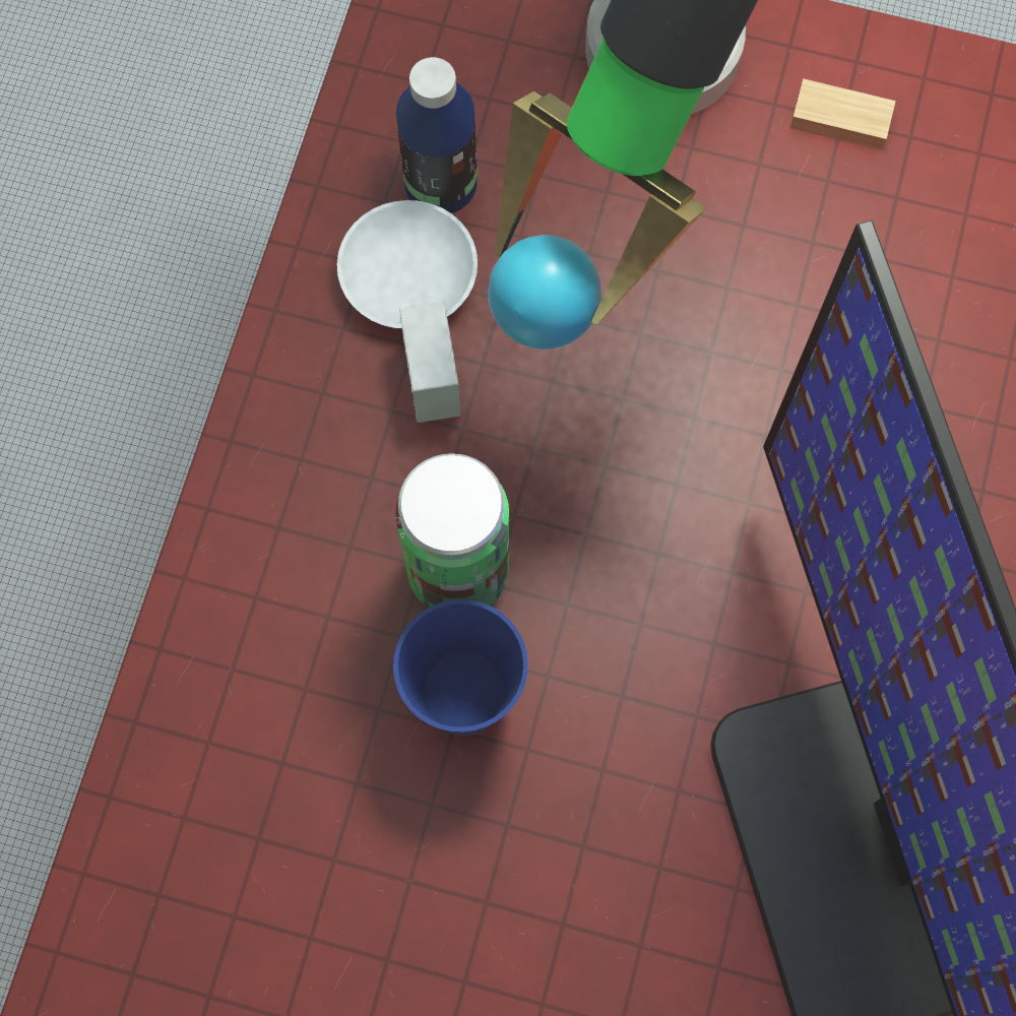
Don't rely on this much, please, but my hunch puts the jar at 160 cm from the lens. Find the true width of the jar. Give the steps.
Distance from the camera ≈ 105.7 cm
Edge pixels: (398, 531), (508, 528)
Apparent size = √((508 - 398)² + (531 - 528)²) = 110 px
Focal length ≈ 1750 px
True size = distance from the camera × apparent size / focal length = 105.7 × 110 / 1750 = 6.6 cm
